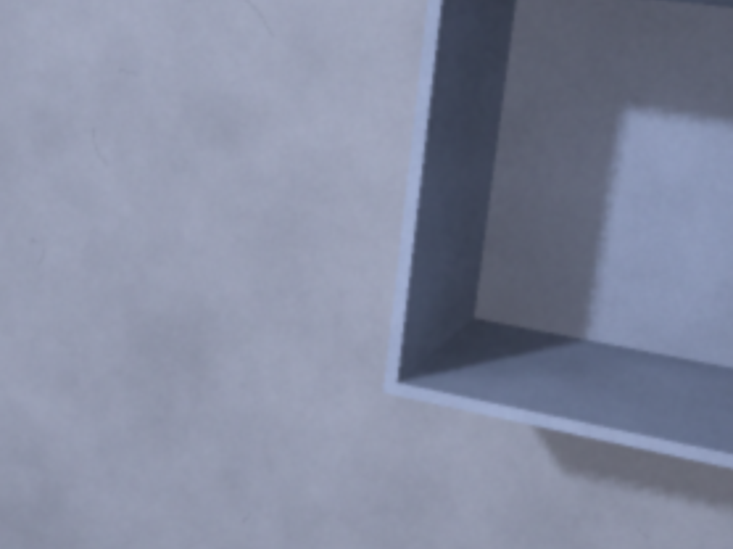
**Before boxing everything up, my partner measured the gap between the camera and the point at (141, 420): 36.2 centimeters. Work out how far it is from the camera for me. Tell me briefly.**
The depth at the point at (141, 420) is 36.2 centimeters.

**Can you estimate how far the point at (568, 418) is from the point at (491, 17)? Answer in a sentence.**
The direct distance between the point at (491, 17) and the point at (568, 418) works out to 10.5 centimeters.

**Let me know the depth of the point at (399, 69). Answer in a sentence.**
The z-distance from the camera to the point at (399, 69) is 30.8 centimeters.

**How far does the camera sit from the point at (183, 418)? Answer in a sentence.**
Along the camera's viewing axis, the point at (183, 418) is 35.6 centimeters out.

